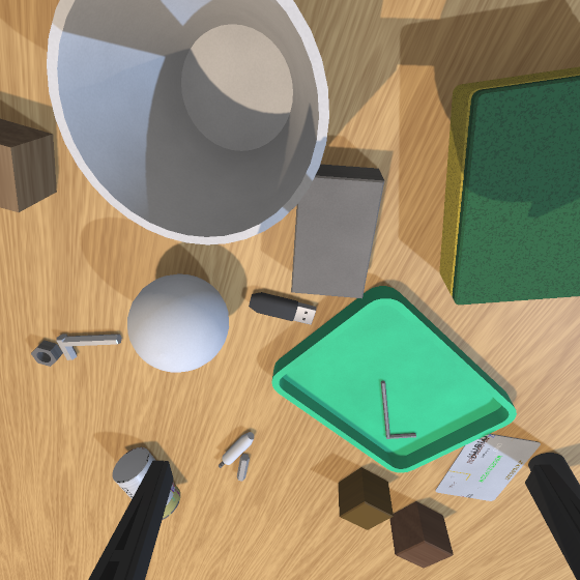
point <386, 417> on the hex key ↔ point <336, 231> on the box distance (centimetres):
17
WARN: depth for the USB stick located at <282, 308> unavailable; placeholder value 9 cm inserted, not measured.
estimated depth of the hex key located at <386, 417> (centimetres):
29
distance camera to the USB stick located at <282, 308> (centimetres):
24
